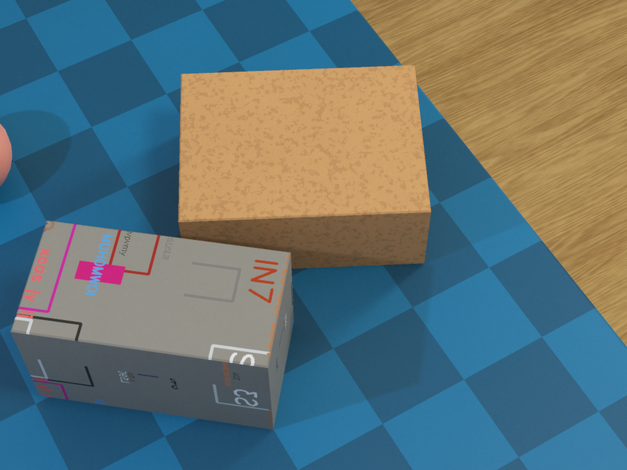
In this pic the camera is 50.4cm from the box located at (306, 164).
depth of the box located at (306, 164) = 50.4cm
